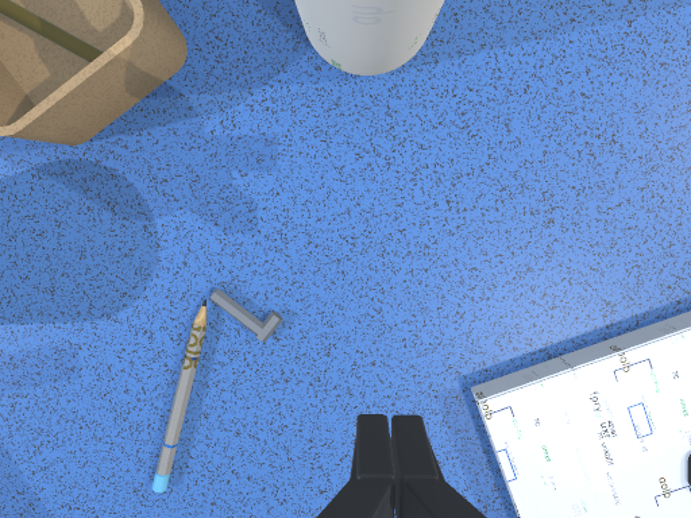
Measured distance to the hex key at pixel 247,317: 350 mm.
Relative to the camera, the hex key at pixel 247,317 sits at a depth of 350 mm.
